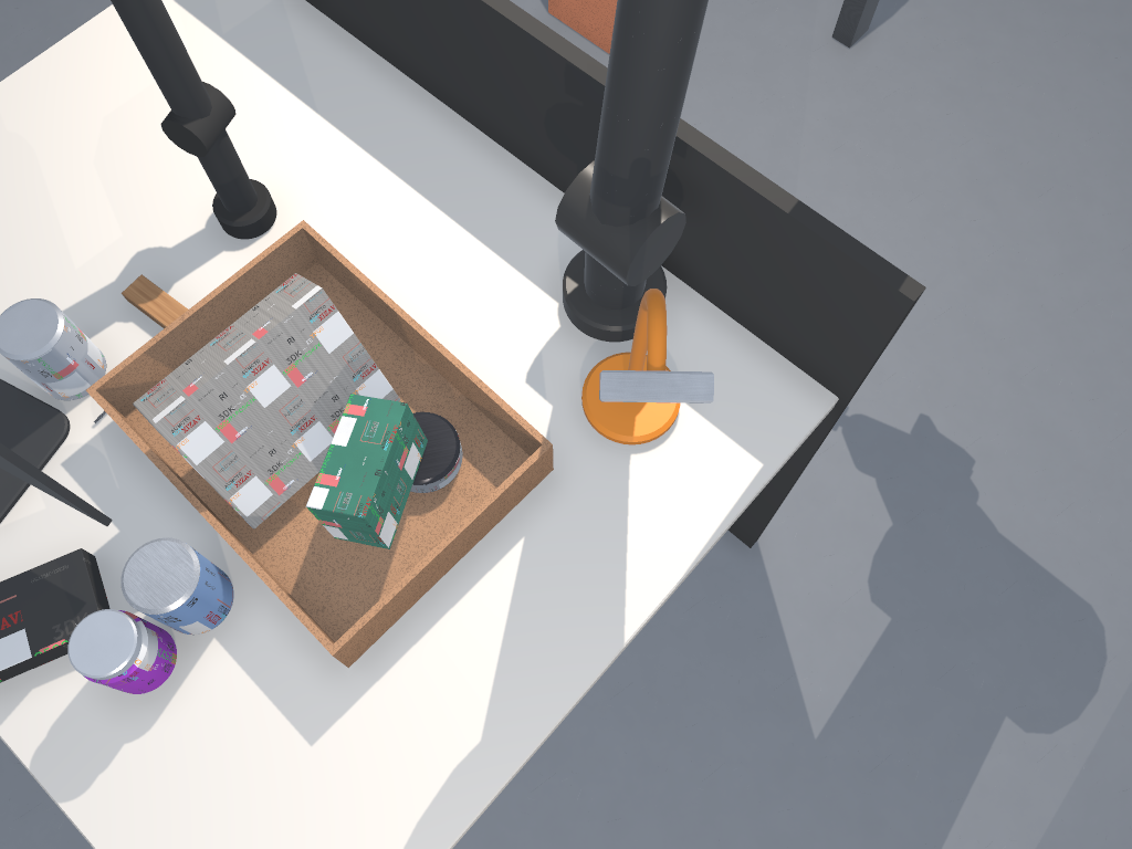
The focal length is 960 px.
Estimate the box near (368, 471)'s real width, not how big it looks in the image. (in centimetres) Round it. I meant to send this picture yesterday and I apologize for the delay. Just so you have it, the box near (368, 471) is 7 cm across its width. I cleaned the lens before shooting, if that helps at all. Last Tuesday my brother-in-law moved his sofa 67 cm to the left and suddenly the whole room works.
7 cm

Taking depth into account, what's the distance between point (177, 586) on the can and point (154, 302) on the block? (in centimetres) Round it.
28 cm

